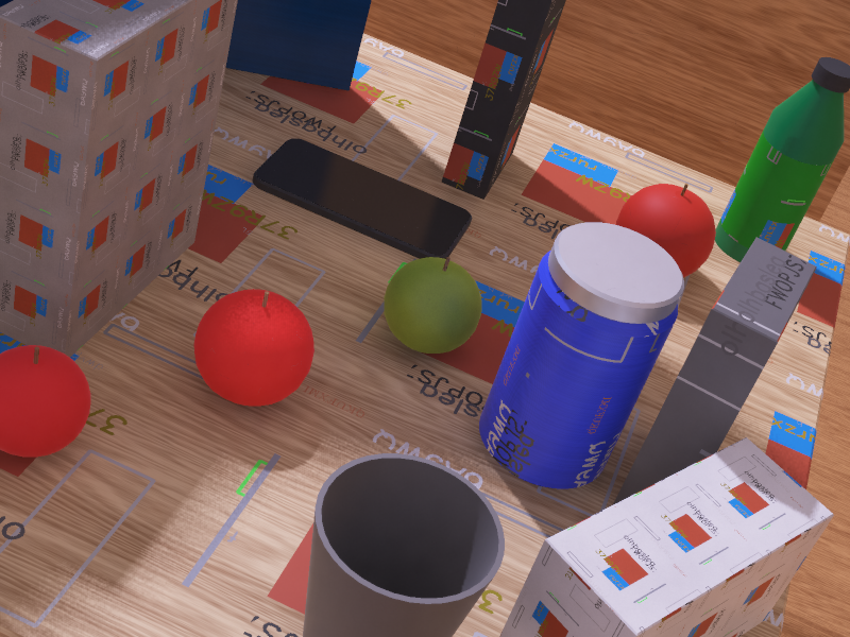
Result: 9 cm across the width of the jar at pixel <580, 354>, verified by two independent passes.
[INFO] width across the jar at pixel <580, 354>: 9 cm
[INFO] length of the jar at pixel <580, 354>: 18 cm
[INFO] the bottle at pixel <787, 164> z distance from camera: 111 cm
